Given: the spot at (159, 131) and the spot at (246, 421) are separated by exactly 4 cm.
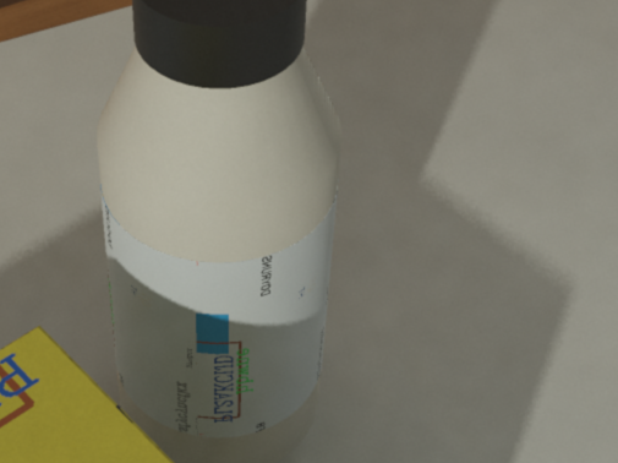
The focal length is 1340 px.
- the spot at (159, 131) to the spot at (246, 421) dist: 4 cm
